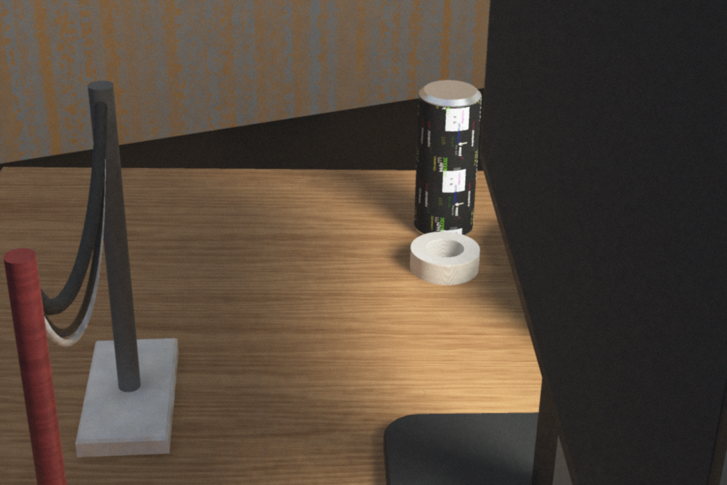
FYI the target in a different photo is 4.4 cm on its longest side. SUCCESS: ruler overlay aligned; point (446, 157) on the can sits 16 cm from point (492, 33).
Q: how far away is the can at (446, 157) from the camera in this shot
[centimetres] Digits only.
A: 86.3
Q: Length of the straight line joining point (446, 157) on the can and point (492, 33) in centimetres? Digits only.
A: 16
